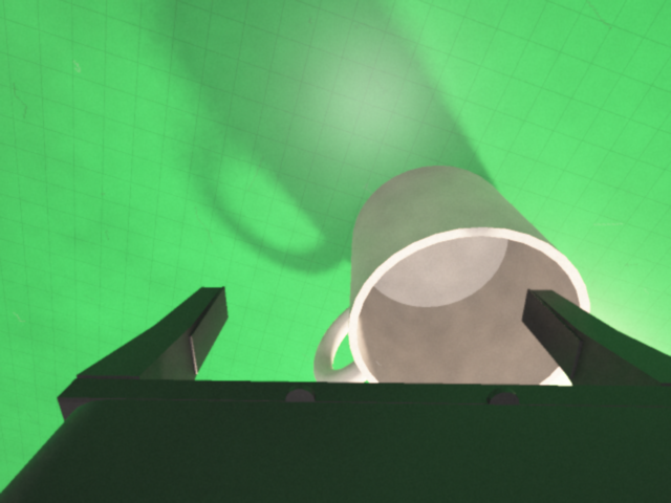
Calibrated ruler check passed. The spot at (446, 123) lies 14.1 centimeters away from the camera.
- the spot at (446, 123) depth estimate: 14.1 centimeters
